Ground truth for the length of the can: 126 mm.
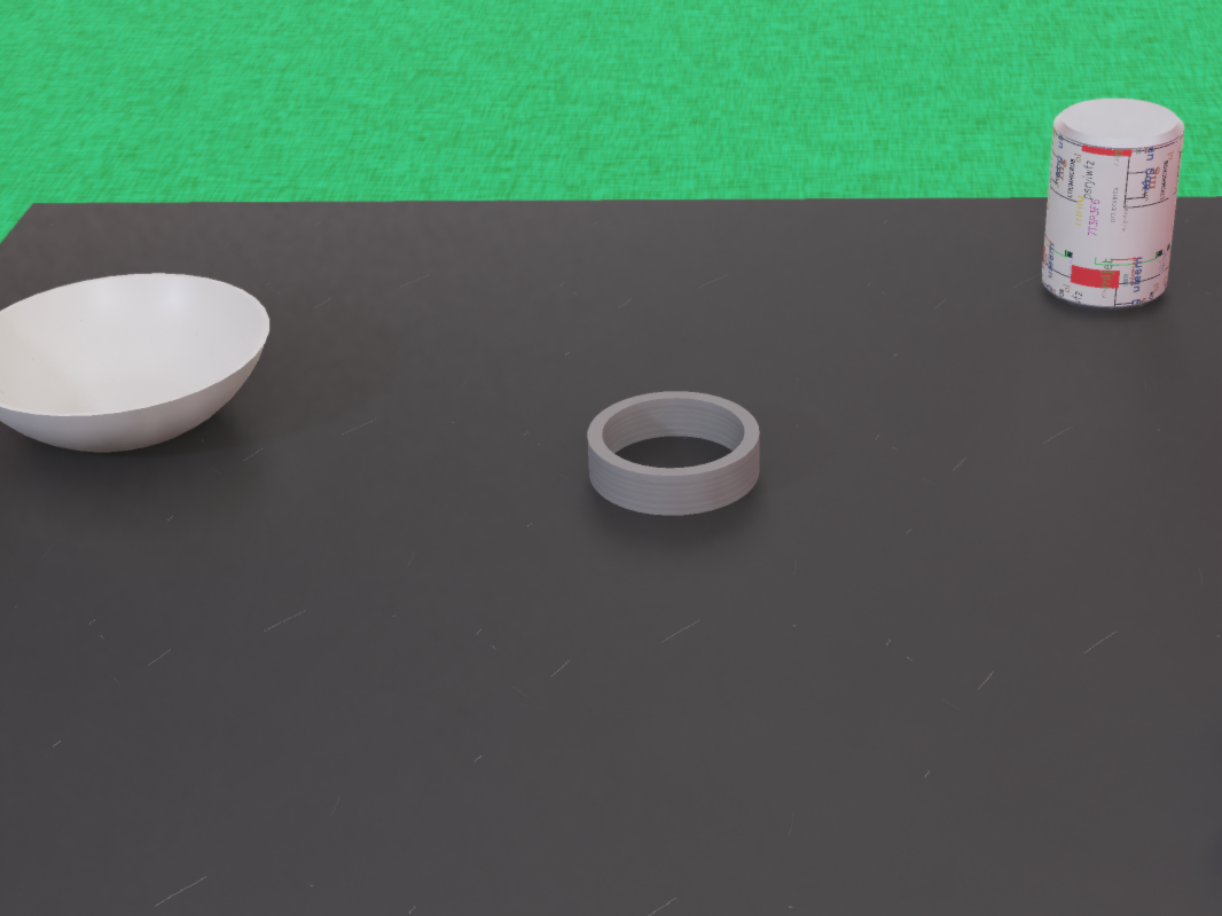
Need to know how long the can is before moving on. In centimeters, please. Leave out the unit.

12.6

